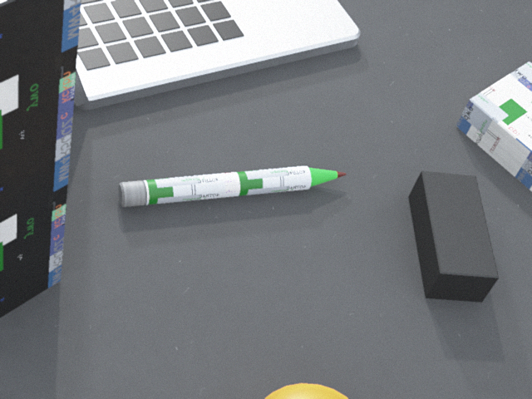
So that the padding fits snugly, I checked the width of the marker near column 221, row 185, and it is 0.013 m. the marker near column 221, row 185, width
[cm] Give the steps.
Actual span = 1.3 cm (your figure)
So the width is 1.3 cm.
